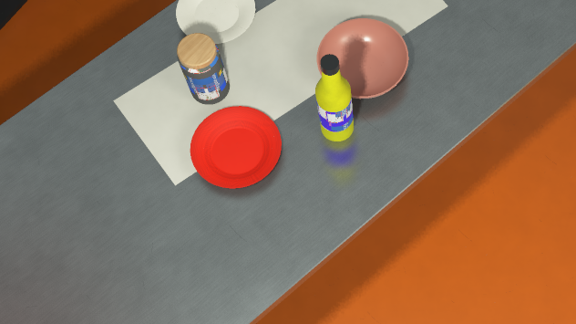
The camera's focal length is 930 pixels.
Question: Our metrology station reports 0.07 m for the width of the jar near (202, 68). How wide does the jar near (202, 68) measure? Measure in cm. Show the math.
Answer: True span = 7.0 cm (as stated)
Answer: 7.0 cm
